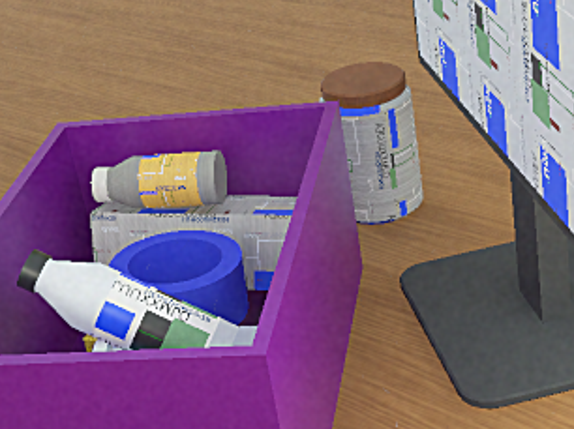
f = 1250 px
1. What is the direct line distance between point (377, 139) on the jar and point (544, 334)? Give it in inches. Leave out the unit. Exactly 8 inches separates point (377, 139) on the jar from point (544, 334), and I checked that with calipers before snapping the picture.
8
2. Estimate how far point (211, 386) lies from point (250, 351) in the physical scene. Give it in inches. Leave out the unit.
1.1
